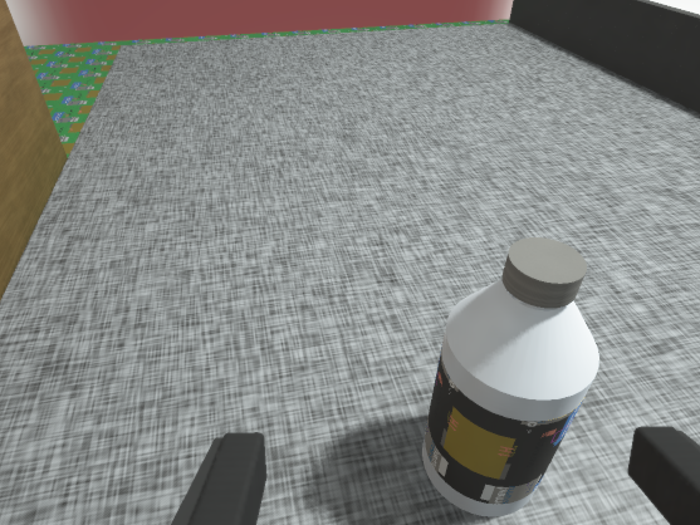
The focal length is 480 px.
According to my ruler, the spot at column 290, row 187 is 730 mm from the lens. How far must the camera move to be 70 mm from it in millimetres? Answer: 660 mm
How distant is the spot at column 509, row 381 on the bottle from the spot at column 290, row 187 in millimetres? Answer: 526 mm
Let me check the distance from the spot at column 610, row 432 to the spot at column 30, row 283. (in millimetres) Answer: 621 mm
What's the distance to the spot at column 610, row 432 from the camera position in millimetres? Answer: 412 mm
